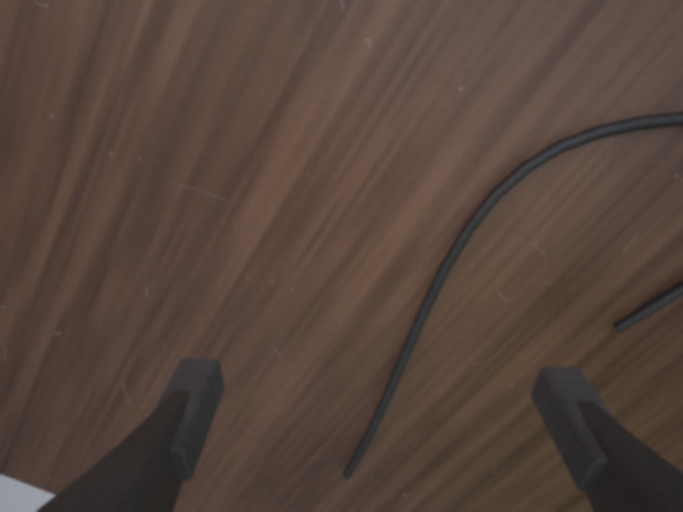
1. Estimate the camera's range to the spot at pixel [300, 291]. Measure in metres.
0.147 m
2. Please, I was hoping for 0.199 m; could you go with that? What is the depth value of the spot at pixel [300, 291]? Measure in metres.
0.147 m
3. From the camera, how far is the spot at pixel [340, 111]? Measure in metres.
0.12 m
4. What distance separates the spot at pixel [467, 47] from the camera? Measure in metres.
0.113 m
